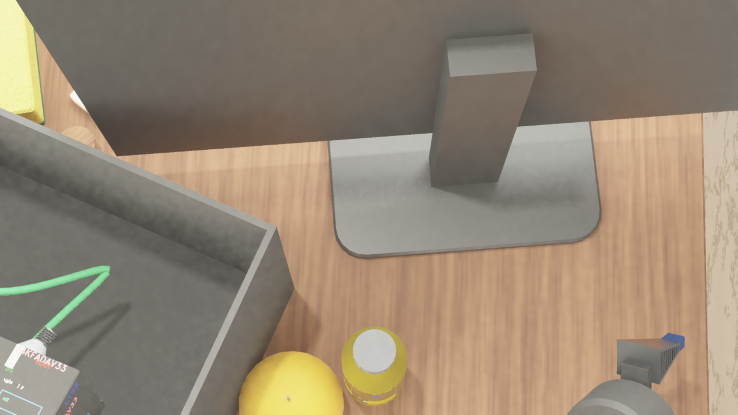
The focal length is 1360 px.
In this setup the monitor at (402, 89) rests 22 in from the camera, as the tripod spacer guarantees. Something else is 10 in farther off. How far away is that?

32 in

